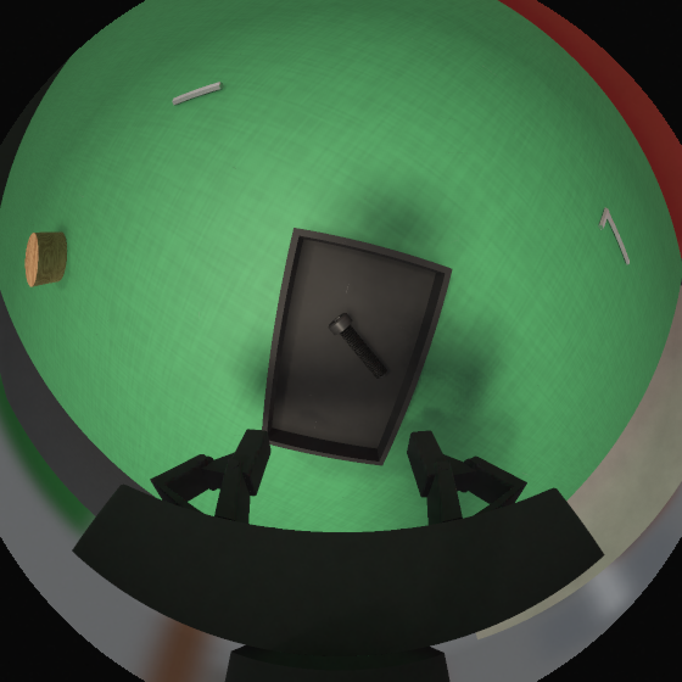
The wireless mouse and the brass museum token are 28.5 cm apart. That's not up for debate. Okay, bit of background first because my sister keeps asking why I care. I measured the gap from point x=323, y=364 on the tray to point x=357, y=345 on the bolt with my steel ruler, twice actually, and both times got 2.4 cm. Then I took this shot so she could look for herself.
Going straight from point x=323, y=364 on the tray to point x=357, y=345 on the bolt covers 2.4 cm.
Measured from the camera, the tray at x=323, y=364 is 12.9 cm away.
